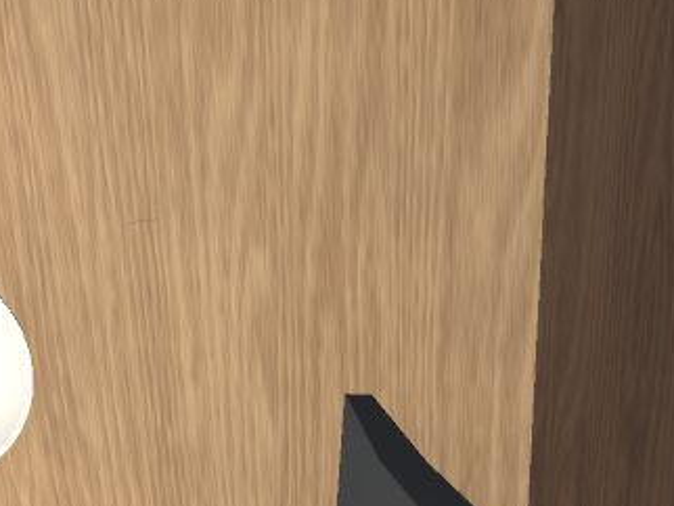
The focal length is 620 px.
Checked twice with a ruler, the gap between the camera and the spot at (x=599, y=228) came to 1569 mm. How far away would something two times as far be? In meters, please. 3.138
